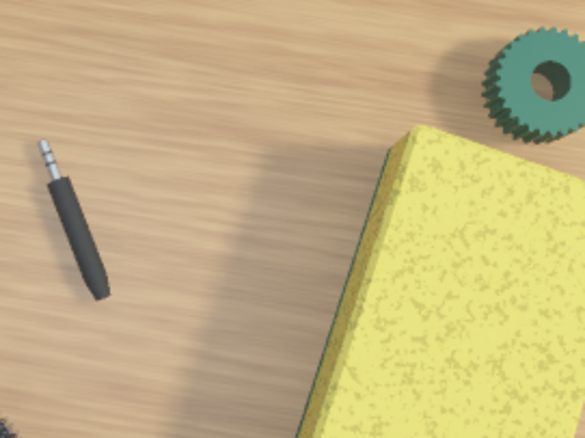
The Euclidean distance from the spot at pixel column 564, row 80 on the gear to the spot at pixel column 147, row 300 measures 15.1 cm.
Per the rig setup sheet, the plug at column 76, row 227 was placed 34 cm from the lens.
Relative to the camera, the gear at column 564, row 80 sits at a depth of 35.6 cm.
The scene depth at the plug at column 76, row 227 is 34 cm.
